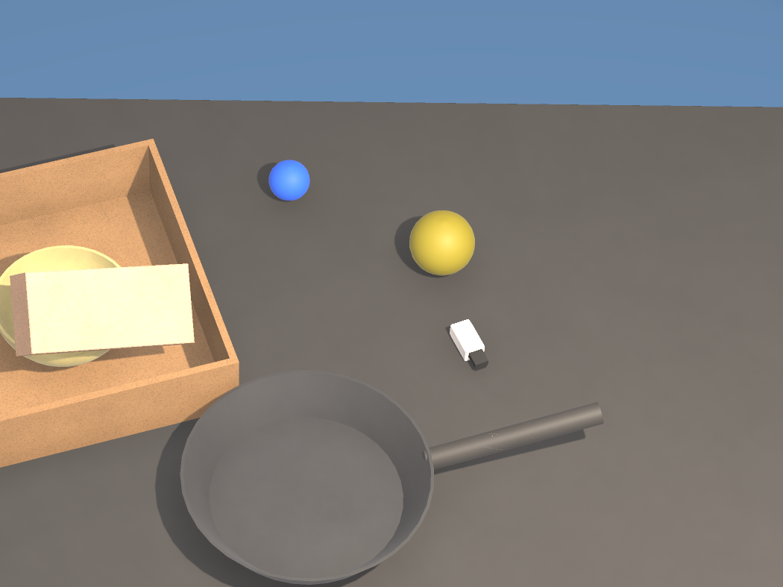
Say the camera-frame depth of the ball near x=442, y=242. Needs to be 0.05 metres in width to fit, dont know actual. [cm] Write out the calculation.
Physical size ~ 6.5 cm
Edge pixels: (409, 242), (474, 242)
Apparent size = 474 - 409 = 65 px
Focal length ~ 2540 px
Depth = focal length * physical size / apparent size = 2540 * 6.5 / 65 = 254.0 cm
